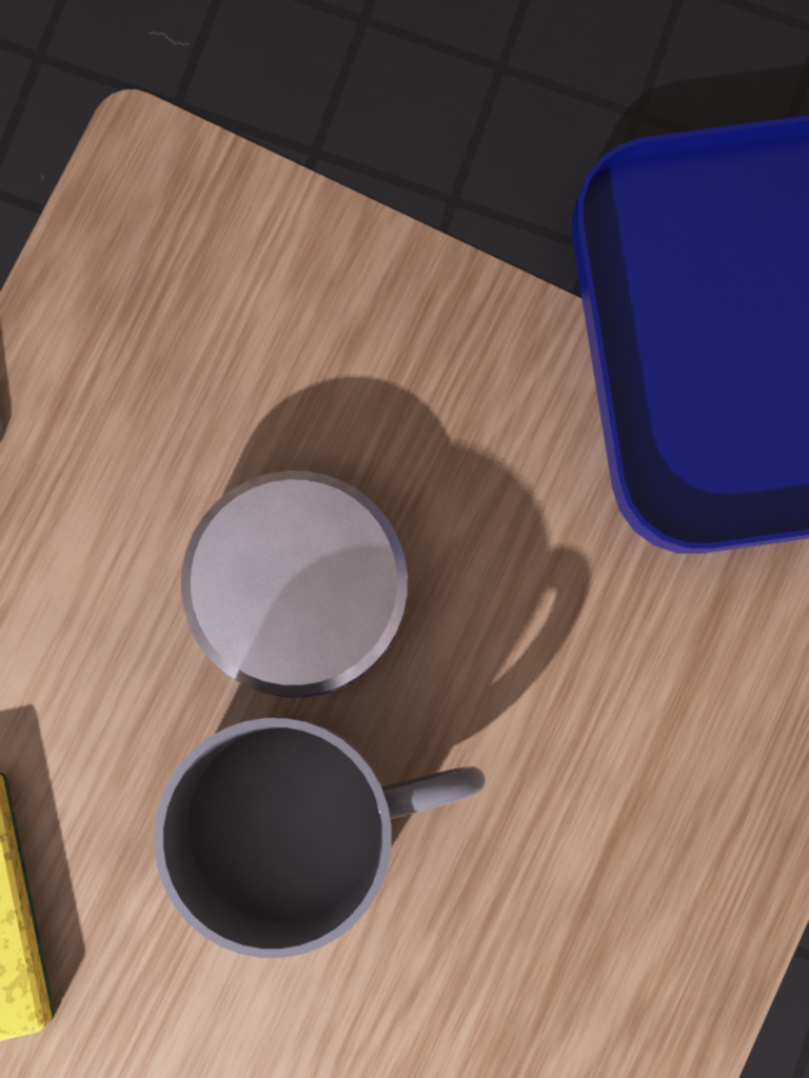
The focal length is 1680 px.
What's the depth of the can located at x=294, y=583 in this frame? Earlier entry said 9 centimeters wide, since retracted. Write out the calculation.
Actual size: about 8.4 cm
Edges: (181, 584), (407, 584)
Apparent size = 407 - 181 = 226 px
Depth = focal length * actual size / apparent size = 1680 * 8.4 / 226 = 62.4 cm
